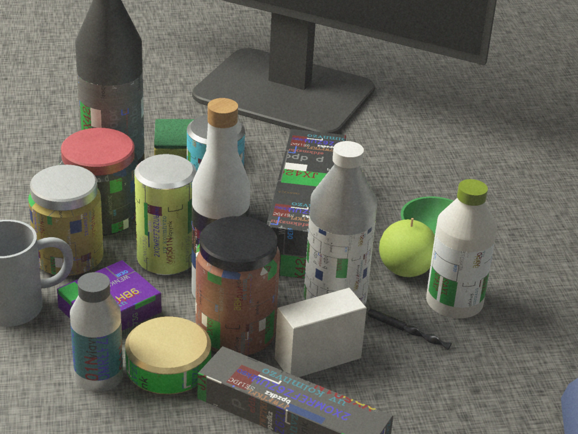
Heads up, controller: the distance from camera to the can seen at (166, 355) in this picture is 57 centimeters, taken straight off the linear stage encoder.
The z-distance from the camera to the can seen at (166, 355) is 57 centimeters.
